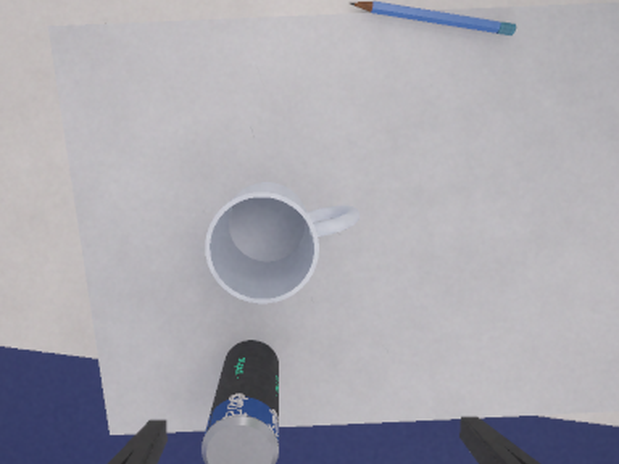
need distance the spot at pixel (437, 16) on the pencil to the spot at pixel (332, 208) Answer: about 6.9in
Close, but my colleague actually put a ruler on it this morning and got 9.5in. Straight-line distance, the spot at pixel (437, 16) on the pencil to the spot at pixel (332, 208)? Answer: 9.5in
